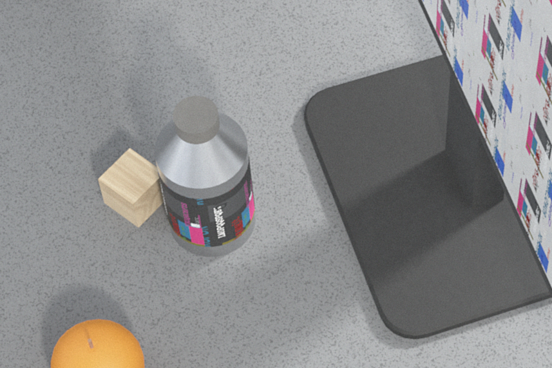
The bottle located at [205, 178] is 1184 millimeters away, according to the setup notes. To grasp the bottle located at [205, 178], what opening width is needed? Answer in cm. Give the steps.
Distance from the camera = 118.4 cm (as stated)
Opposite edges: (160, 183), (250, 168)
Apparent size = sqrt((250 - 160)^2 + (183 - 168)^2) = 91 px
Focal length: about 1730 px
Actual size = distance from the camera * apparent size / focal length = 118.4 * 91 / 1730 = 6.2 cm
